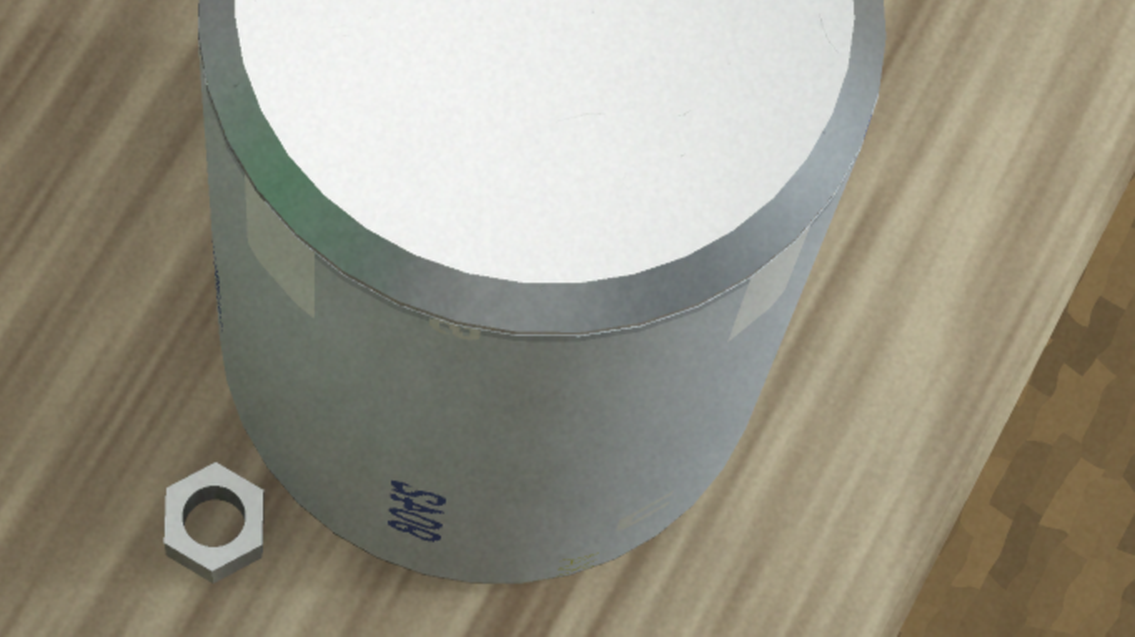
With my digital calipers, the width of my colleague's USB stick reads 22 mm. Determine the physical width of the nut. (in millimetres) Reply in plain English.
Just about 13 mm.
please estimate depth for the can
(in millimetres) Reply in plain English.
Somewhere near 348 mm.
